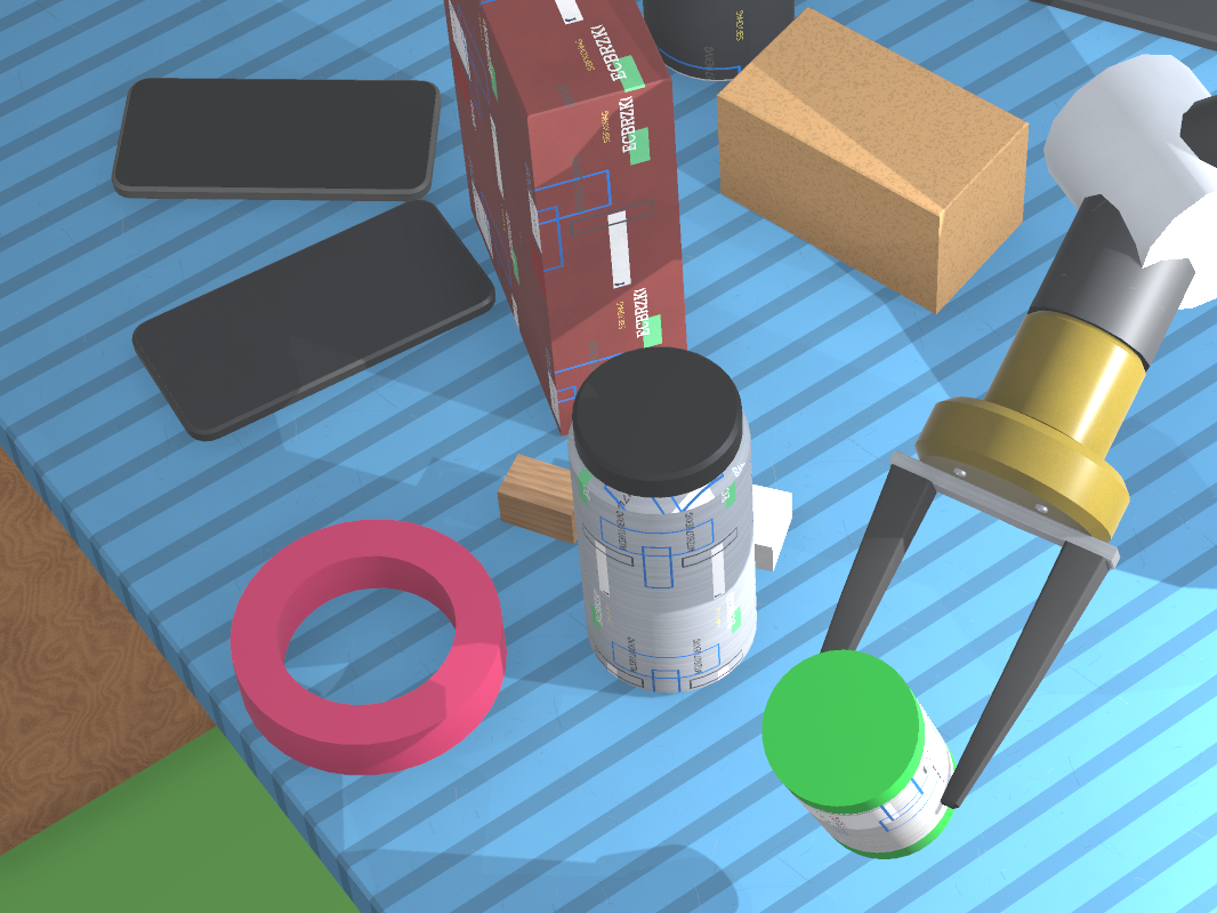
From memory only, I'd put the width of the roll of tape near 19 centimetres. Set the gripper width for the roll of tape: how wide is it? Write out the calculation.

Distance ≈ 142.4 cm
Endpoints: (234, 668), (503, 626)
Size in the image = √((503 - 234)² + (668 - 626)²) = 272 px
Focal length ≈ 3380 px
Real size = distance · size in the image / focal length = 142.4 · 272 / 3380 = 11.5 cm
